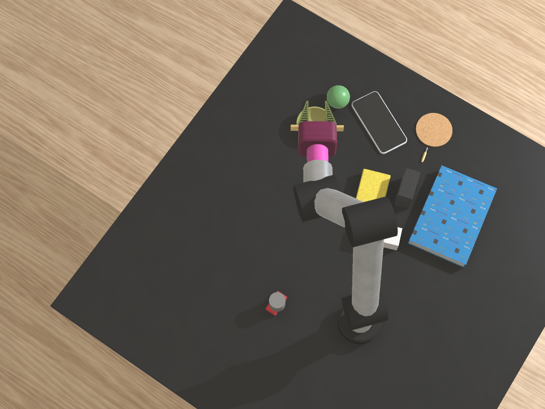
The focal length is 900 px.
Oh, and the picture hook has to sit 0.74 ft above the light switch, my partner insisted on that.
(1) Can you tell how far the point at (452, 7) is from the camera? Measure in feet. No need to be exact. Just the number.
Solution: 10
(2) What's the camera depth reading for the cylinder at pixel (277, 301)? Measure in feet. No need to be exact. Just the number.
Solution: 7
